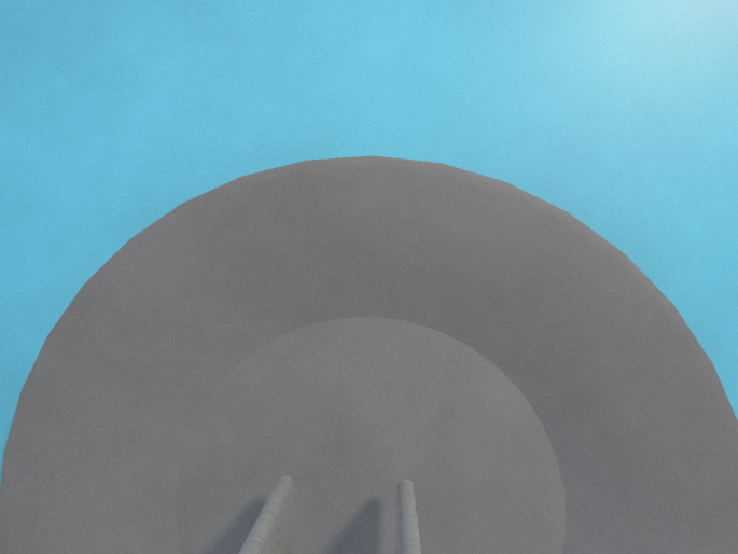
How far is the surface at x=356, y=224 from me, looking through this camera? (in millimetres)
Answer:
Around 143 mm.
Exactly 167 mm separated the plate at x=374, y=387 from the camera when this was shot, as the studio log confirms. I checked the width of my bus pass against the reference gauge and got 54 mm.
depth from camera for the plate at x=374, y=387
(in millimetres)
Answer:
167 mm.
